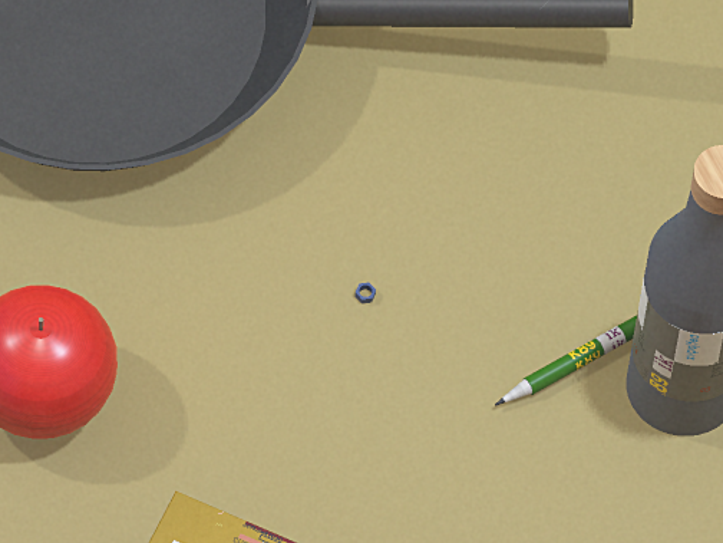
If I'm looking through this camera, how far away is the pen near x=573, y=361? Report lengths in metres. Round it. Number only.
3.7

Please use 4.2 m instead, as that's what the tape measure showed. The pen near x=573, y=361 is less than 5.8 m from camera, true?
Yes.

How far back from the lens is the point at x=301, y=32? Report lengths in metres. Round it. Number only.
4.3

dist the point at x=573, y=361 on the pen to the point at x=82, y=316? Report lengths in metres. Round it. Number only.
0.3

